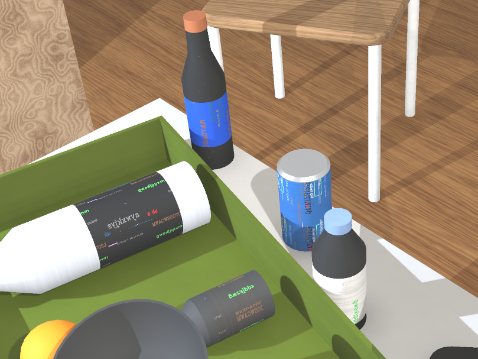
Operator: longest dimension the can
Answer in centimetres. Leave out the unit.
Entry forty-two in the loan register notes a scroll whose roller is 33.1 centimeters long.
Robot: 13.3
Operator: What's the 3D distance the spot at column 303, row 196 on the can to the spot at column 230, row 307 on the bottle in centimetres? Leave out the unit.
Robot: 17
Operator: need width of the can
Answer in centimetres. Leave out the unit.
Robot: 6.4
